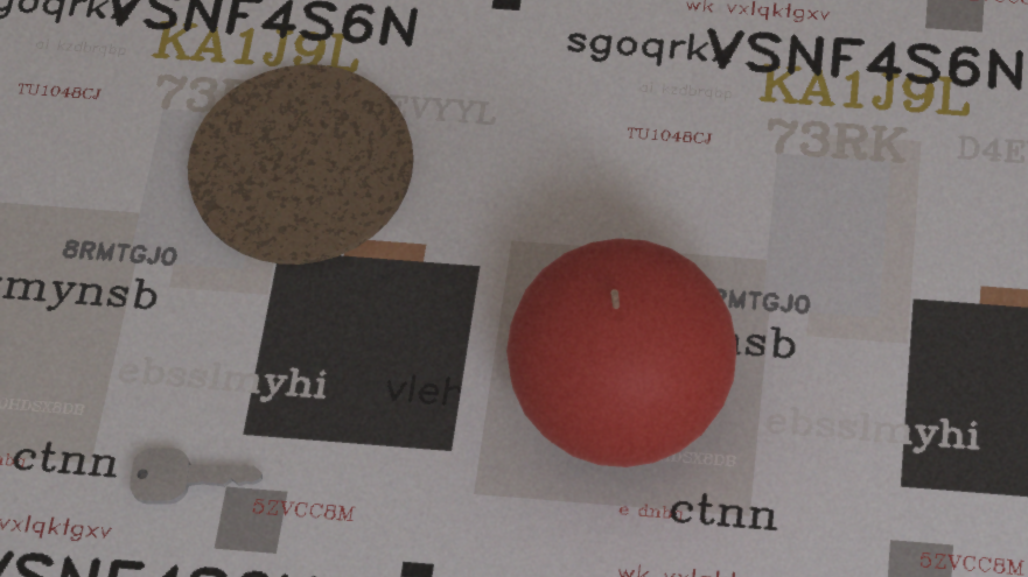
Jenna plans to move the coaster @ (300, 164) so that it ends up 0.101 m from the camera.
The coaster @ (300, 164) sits 1.002 m from the camera.
